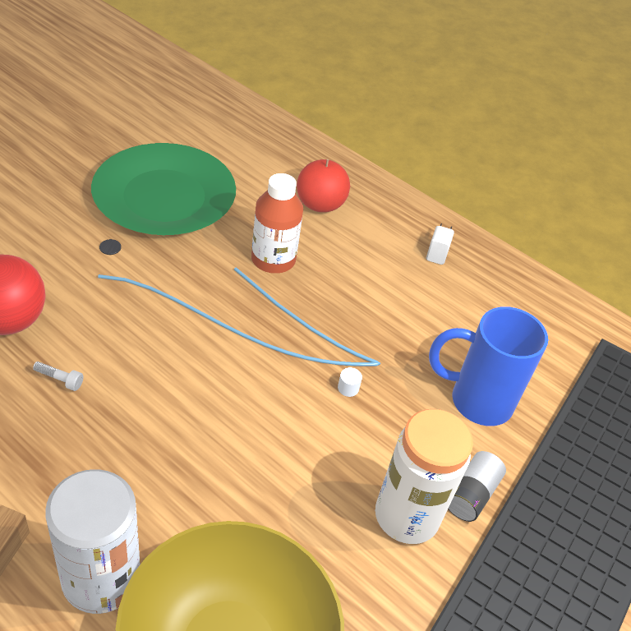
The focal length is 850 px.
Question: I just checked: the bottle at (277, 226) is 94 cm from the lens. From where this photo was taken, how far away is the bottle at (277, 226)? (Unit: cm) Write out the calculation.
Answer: Depth ≈ 94.0 cm (as stated)
Answer: 94.0 cm
